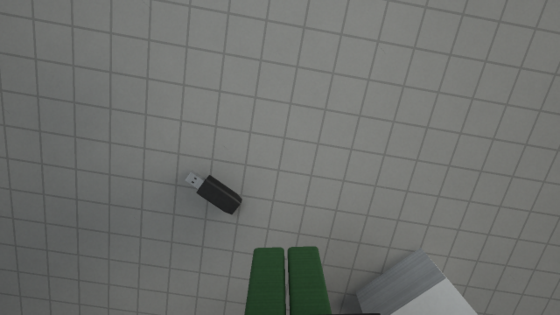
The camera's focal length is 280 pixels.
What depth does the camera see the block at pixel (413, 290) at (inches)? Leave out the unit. 8.1
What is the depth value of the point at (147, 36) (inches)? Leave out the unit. 7.4
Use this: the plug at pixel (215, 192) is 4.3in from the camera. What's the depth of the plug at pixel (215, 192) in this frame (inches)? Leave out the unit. 4.3
